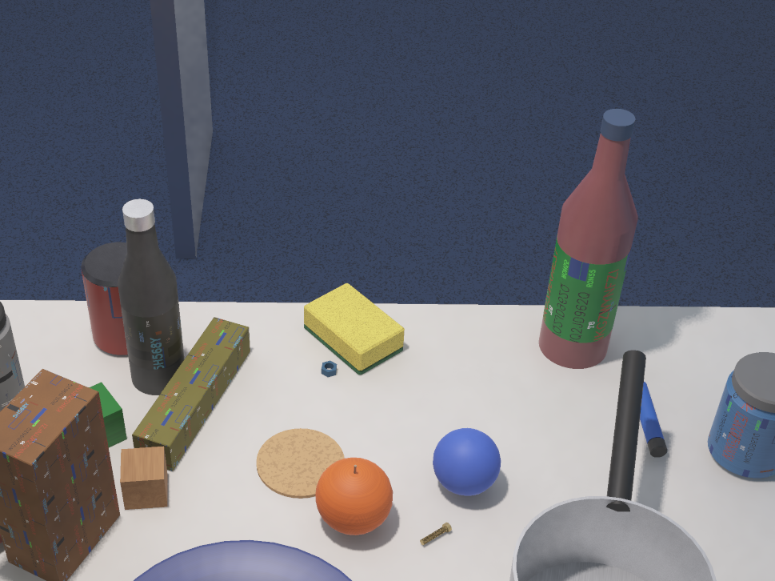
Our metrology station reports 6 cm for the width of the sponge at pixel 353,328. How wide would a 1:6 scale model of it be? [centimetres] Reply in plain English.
It works out to 1 cm.
